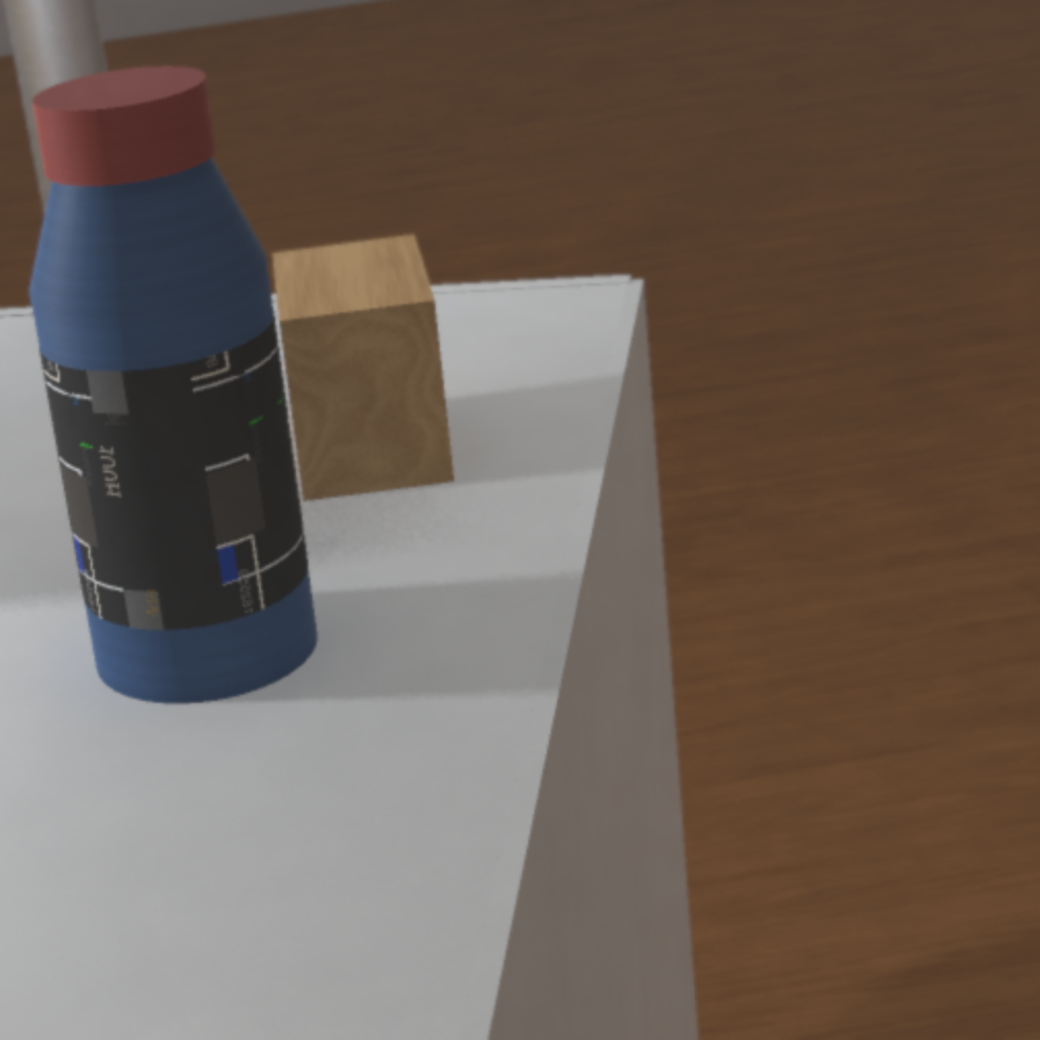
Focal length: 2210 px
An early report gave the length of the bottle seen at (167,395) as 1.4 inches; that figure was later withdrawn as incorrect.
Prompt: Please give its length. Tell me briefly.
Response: Around 4.5 inches long.

